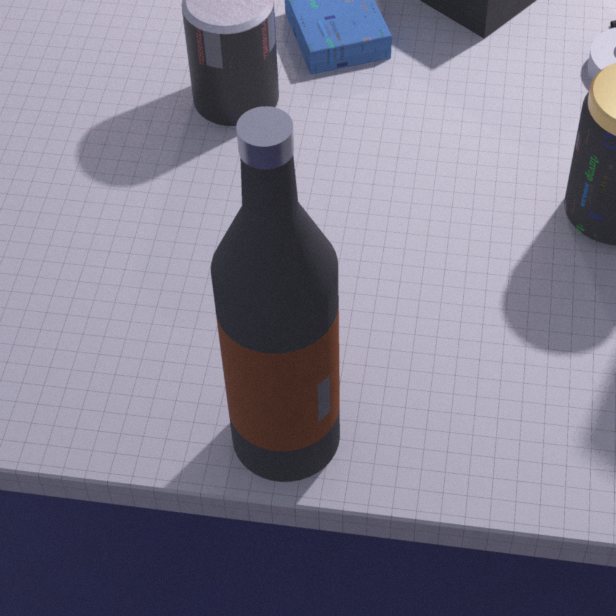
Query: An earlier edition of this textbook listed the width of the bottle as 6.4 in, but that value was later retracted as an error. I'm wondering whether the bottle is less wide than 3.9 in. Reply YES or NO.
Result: YES.
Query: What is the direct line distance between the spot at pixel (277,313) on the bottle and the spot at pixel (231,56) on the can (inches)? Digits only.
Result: 14.2
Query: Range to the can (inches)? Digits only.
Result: 41.6
